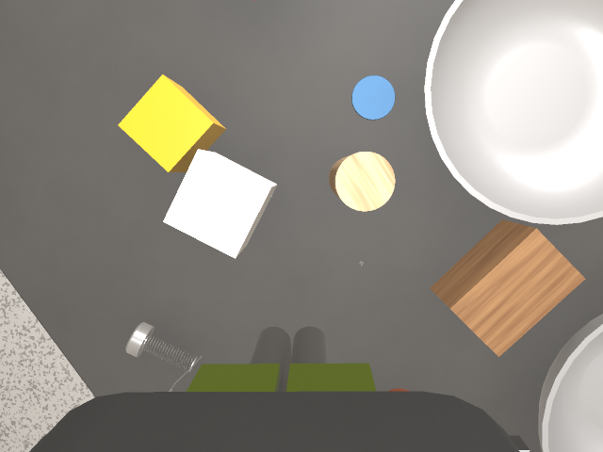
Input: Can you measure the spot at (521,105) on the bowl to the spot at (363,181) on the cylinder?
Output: 122 mm
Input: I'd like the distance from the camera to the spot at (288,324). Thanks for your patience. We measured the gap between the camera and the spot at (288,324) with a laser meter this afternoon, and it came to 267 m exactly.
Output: Roughly 267 mm. The 267 m figure must have the wrong number or unit.
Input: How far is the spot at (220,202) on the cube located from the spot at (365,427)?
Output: 157 mm
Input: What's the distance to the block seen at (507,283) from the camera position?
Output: 221 mm
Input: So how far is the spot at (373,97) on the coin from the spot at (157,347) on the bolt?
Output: 187 mm
